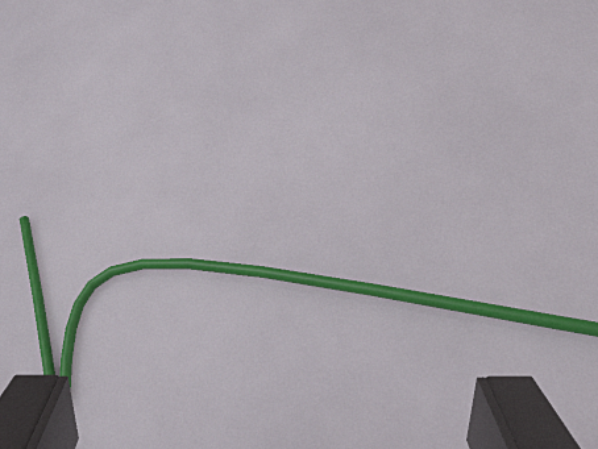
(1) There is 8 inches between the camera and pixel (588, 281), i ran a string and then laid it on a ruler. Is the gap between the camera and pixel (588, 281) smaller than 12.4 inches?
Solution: yes
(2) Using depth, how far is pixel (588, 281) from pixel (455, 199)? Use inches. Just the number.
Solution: 2
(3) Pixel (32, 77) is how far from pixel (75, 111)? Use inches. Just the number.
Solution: 1.8
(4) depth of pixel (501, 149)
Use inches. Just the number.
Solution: 9.2
